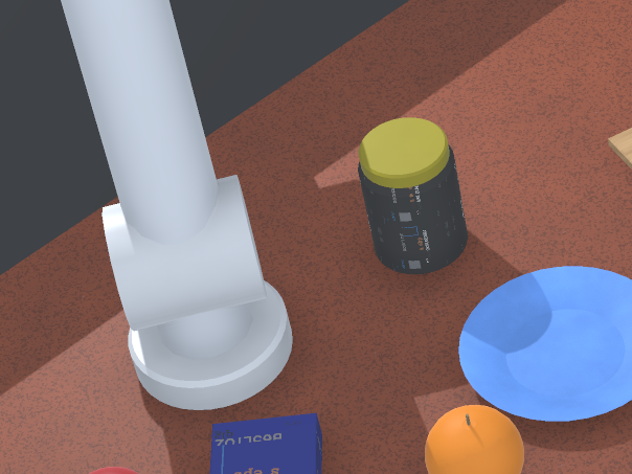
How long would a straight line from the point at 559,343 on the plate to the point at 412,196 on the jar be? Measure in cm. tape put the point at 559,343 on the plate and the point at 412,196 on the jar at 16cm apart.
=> 16 cm
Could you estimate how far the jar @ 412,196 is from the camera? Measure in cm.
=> 172 cm
